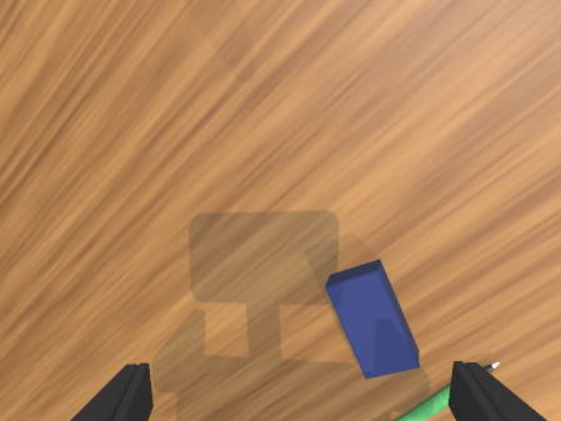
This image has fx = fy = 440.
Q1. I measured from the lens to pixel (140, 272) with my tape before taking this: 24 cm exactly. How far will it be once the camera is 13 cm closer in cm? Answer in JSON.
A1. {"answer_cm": 11}

